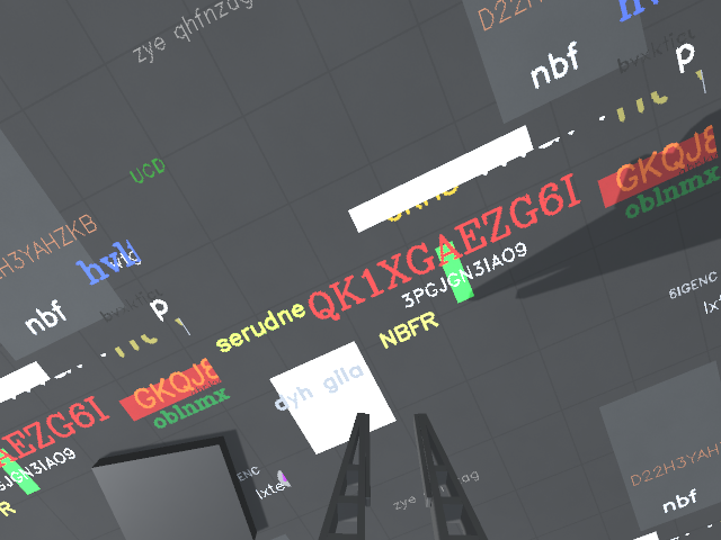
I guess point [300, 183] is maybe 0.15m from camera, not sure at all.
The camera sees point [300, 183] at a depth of 0.16m.
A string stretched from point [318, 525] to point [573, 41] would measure 0.29m.
